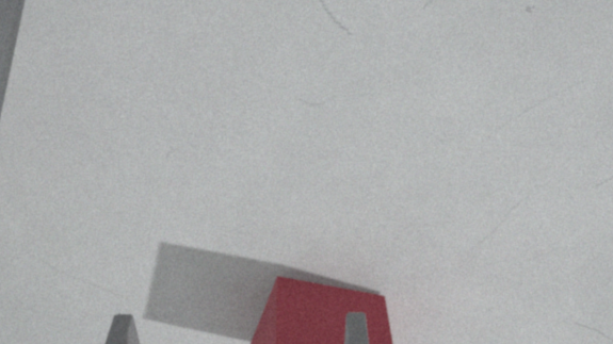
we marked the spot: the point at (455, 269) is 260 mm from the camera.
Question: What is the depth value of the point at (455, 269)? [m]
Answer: 0.26 m

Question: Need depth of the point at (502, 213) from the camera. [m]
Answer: approximately 0.24 m

